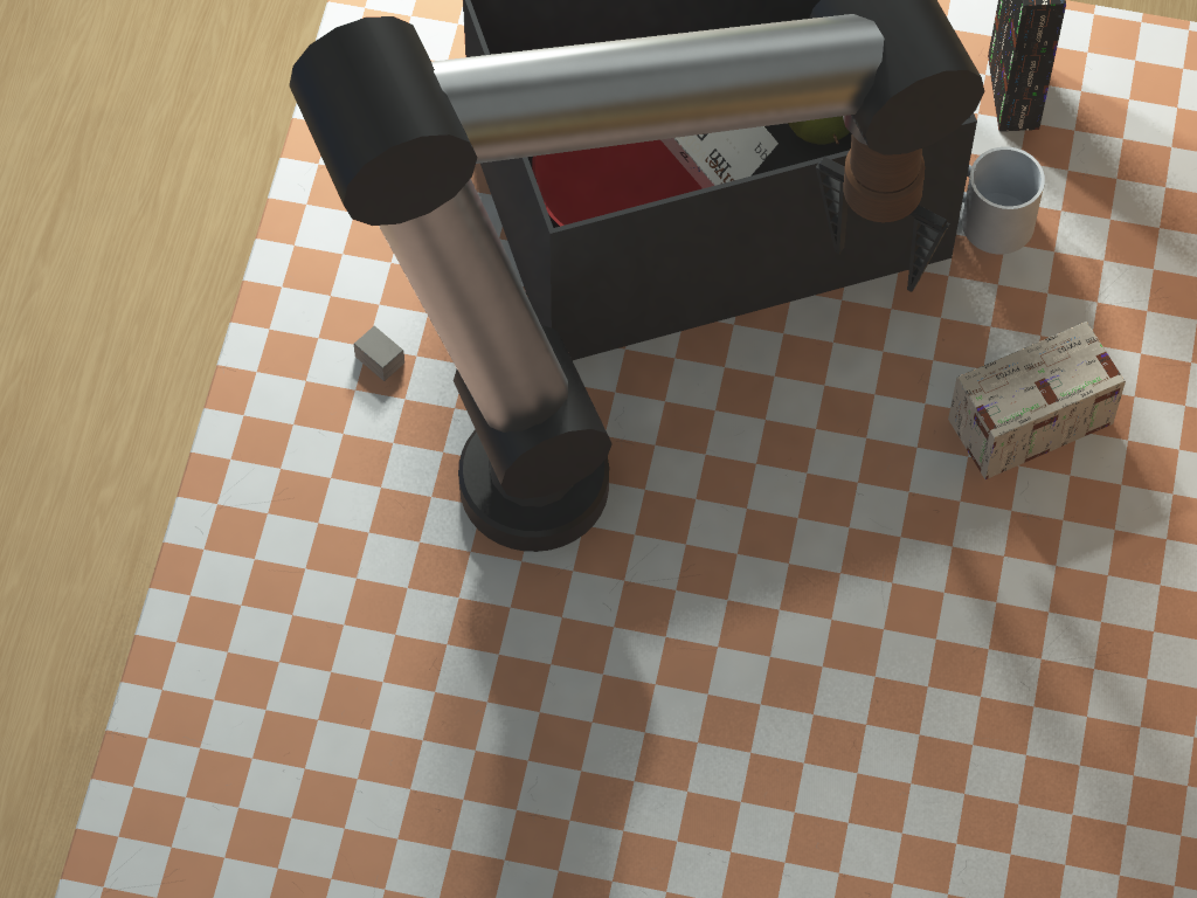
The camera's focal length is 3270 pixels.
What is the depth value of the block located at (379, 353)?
2.9m

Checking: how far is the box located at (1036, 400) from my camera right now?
2.82m

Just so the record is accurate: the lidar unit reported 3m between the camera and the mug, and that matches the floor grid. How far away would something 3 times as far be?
9m

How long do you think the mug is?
0.1m

